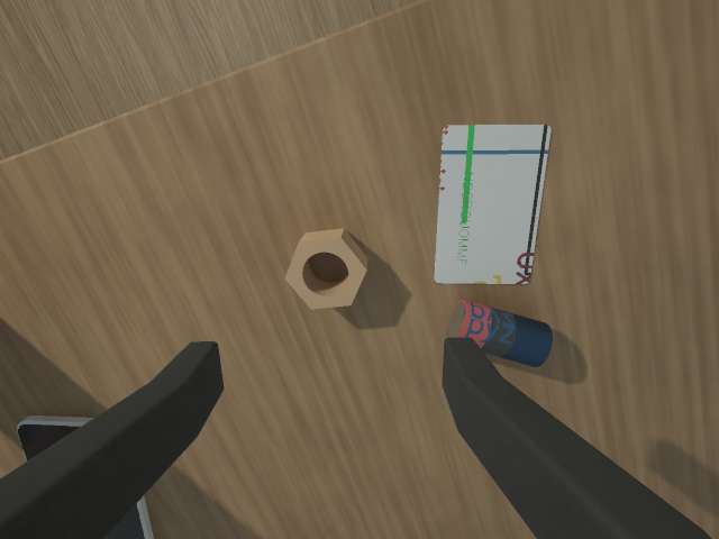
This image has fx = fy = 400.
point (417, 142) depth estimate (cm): 20.8
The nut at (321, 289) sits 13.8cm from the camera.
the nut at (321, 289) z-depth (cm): 13.8
